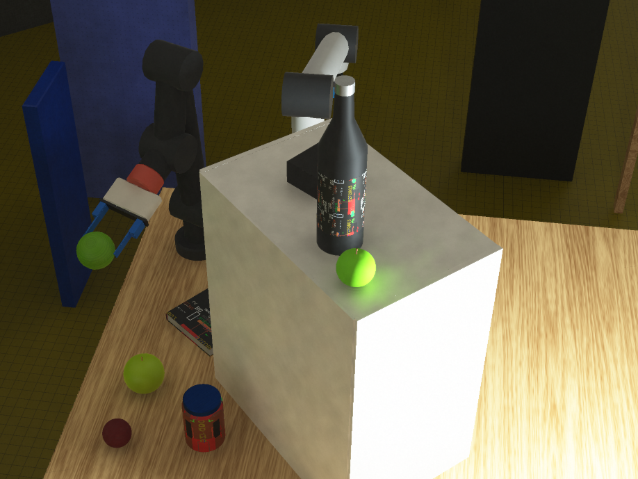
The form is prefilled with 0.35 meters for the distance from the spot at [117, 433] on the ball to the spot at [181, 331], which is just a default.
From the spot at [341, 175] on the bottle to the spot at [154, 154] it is 0.73 meters.
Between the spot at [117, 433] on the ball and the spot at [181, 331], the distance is 0.34 meters.
